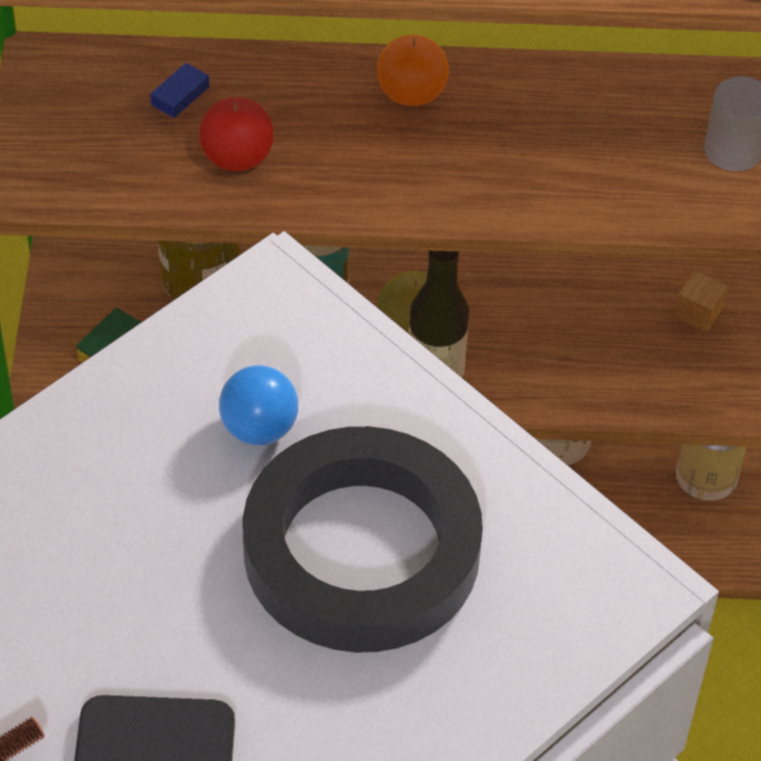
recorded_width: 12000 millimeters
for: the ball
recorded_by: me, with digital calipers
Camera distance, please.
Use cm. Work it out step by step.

12000 millimeters can't be right, so I'll go by the picture.
Actual size: about 3.9 cm
Endpoints: (218, 405), (297, 405)
Apparent size = 297 - 218 = 79 px
Focal length: about 2300 px
Distance from the camera = focal length * actual size / apparent size = 2300 * 3.9 / 79 = 113.5 cm
